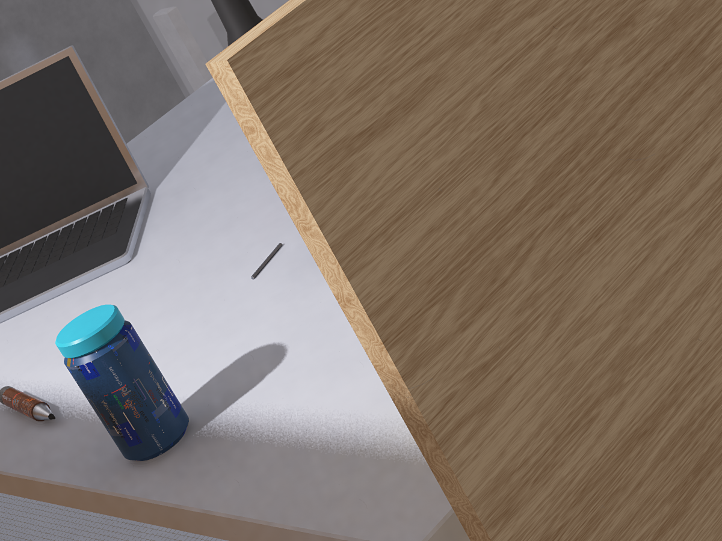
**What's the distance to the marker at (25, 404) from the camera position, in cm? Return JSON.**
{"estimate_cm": 158.8}

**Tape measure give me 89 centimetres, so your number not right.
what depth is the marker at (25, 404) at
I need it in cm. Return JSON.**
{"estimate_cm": 89}

